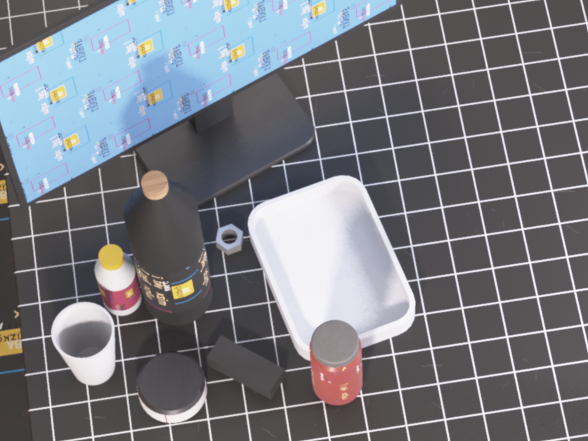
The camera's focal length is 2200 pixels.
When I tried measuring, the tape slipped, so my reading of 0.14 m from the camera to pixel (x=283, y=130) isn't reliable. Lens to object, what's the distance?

around 2.89 m

